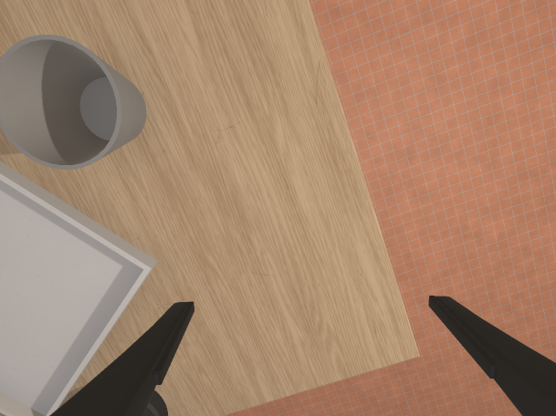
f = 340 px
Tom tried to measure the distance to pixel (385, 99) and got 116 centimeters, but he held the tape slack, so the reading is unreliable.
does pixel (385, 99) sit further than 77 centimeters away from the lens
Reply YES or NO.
YES

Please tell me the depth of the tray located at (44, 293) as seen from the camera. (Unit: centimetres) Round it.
33 centimeters

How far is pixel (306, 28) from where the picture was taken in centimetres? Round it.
28 centimeters

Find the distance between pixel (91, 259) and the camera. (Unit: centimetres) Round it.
33 centimeters

